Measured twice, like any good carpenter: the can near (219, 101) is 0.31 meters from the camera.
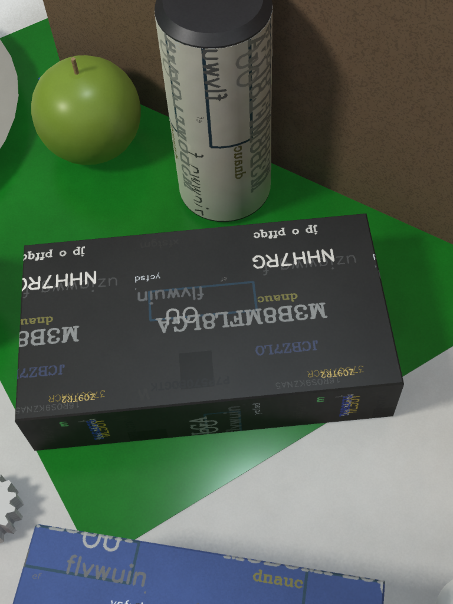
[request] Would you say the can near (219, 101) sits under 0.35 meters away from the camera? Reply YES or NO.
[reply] YES
